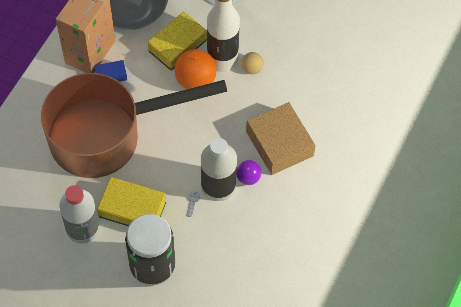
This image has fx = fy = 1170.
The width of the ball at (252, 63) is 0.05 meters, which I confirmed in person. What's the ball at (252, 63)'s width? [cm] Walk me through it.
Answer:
Actual size = 5.0 cm (from the question)
No estimate is needed, so the answer is 5.0 cm.
